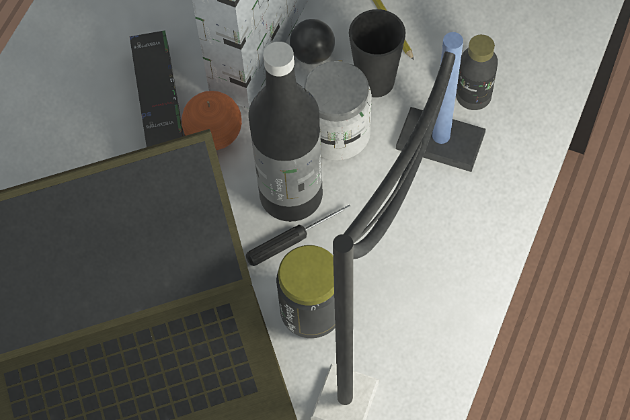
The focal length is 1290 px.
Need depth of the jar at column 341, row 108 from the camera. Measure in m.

approximately 1.47 m

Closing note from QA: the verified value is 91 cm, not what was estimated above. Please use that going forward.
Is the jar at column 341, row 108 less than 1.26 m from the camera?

yep

